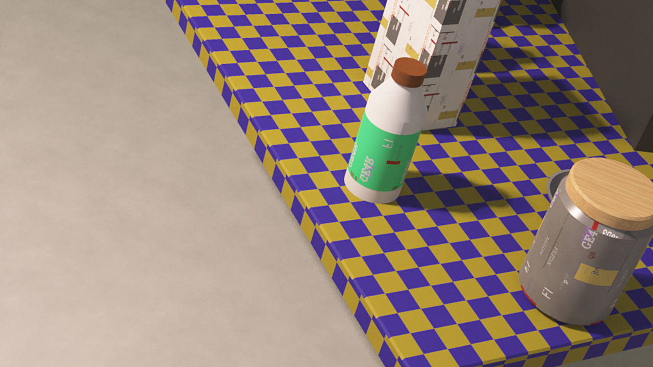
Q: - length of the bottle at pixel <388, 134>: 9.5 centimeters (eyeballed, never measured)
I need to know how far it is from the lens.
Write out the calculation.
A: Actual span: about 14.5 cm
Edge pixels: (366, 201), (413, 58)
Span in pixels = sqrt((413 - 366)^2 + (201 - 58)^2) = 151 px
Focal length: about 1090 px
Depth = focal length * actual span / span in pixels = 1090 * 14.5 / 151 = 104.7 cm
